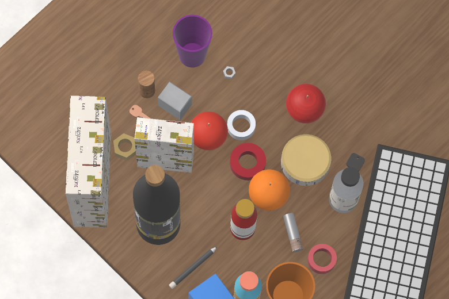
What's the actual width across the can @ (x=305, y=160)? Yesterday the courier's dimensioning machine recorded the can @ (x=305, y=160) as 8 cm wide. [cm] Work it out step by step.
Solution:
True size: about 8.0 cm, as given
There's nothing to calculate: the width is 8.0 cm.
